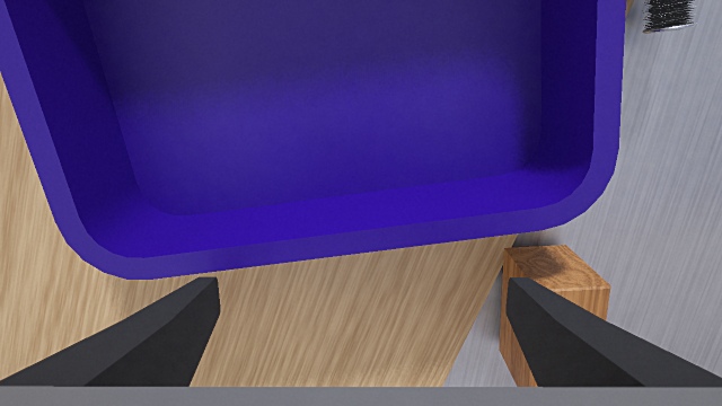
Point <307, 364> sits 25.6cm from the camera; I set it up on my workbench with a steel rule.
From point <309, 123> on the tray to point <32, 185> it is 13.8cm.
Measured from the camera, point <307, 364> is 25.6cm away.
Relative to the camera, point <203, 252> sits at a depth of 17.7cm.
